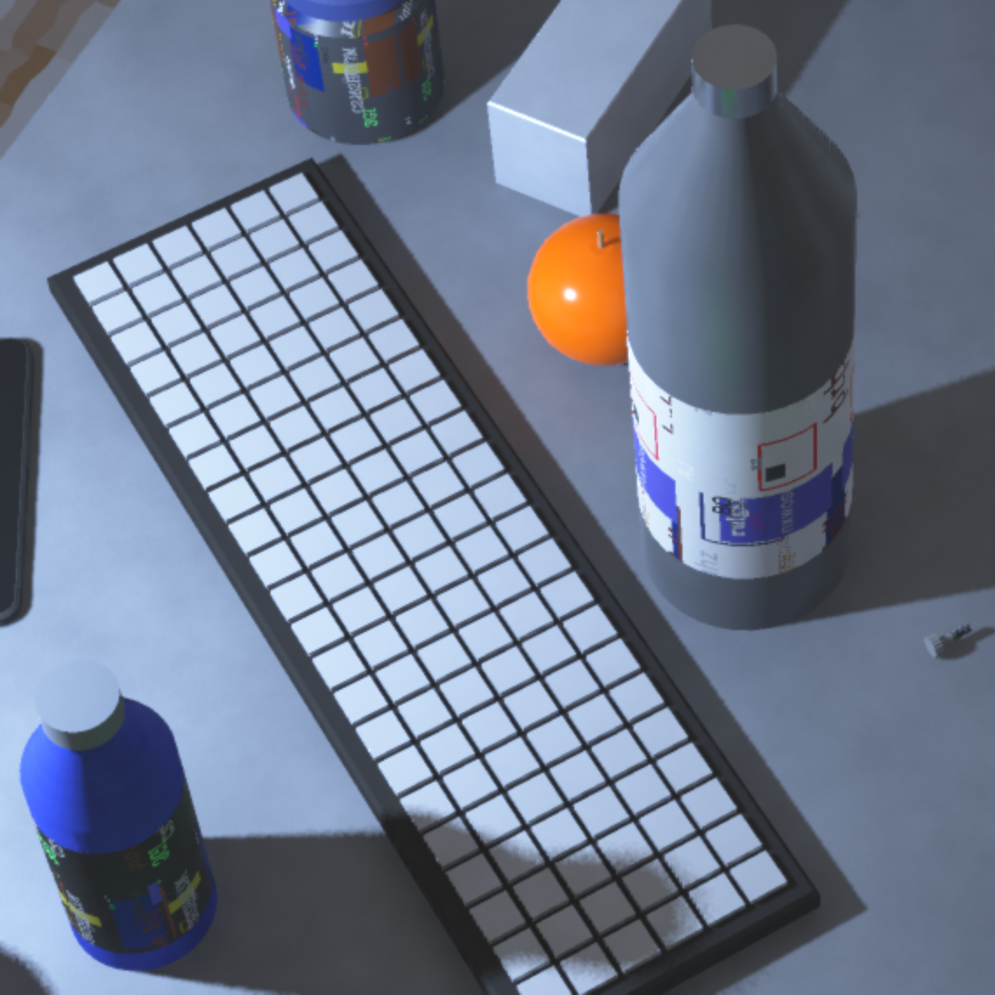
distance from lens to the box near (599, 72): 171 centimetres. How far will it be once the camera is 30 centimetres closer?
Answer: 141 centimetres
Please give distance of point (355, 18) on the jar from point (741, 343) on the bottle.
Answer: 35 centimetres
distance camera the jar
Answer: 168 centimetres
